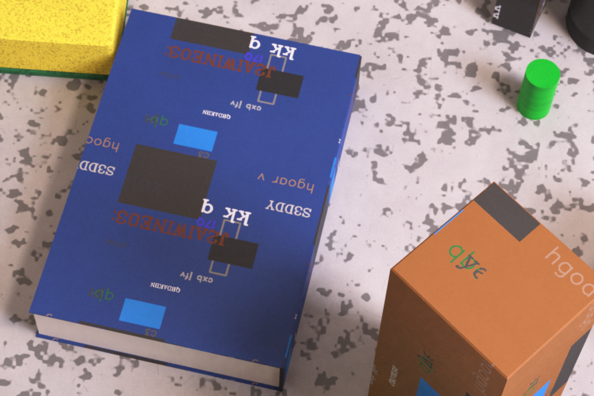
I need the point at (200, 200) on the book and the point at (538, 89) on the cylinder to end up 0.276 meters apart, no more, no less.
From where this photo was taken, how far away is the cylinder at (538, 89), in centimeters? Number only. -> 96.6
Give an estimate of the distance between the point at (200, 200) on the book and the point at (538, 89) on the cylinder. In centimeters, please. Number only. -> 21.4
